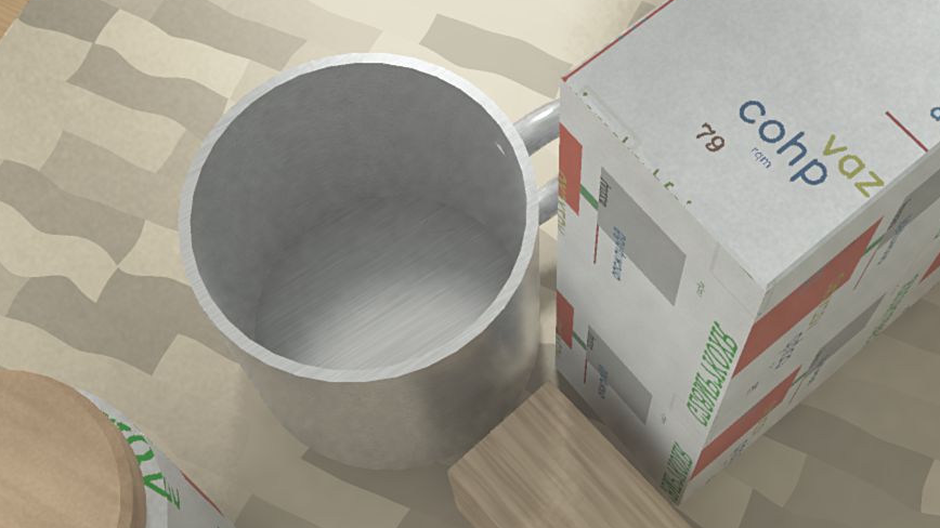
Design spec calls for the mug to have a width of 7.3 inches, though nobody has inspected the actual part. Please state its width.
about 3.6 inches
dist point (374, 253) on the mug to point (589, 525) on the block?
about 4.8 inches
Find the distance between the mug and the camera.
about 17.4 inches
